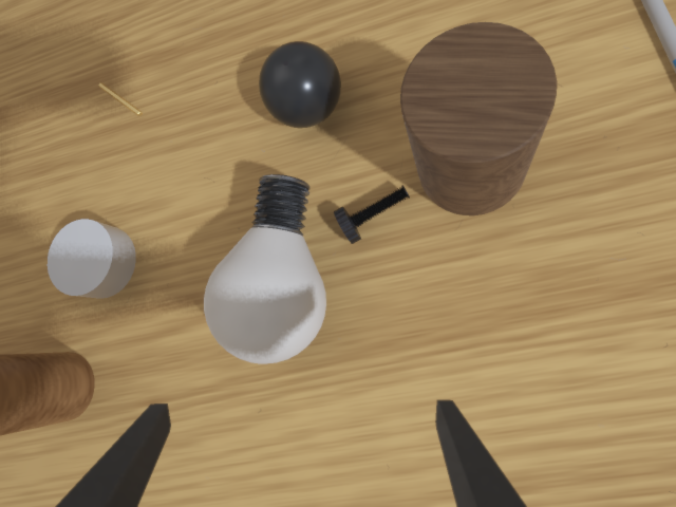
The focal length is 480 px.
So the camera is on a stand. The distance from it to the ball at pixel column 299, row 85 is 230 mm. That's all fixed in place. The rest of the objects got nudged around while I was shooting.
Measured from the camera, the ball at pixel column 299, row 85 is 230 mm away.
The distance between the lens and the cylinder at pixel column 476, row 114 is 167 mm.
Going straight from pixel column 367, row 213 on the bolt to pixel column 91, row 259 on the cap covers 156 mm.
